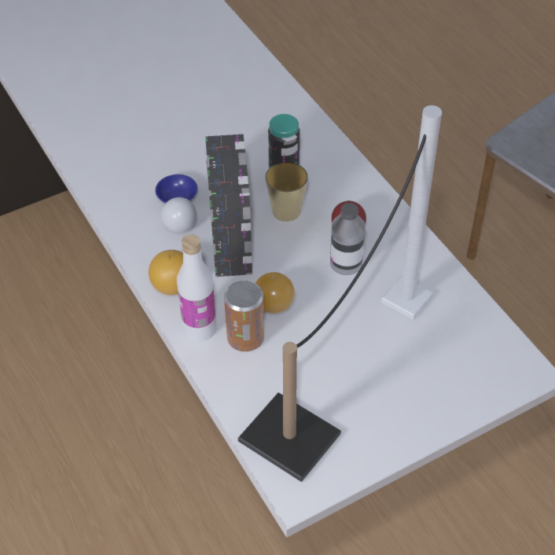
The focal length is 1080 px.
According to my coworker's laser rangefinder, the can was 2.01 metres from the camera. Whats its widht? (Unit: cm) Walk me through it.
Distance = 201.0 cm (as stated)
Opposite edges: (225, 317), (263, 315)
Span in the image = √((263 − 225)² + (317 − 315)²) = 38 px
Physical span = distance × span in the image / focal length = 201.0 × 38 / 1080 = 7.1 cm
